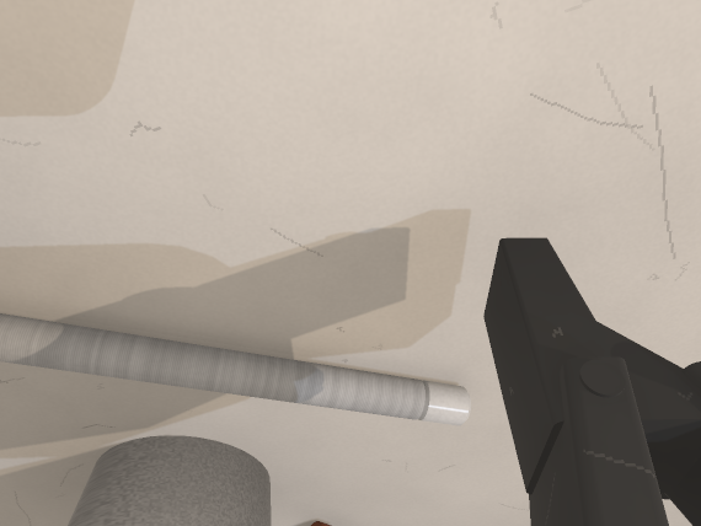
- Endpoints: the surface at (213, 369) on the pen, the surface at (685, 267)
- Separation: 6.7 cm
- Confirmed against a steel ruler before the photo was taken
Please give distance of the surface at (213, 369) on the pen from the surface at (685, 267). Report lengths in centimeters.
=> It's 6.7 centimetres.
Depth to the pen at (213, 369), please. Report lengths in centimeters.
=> 7.9 centimetres from the camera.
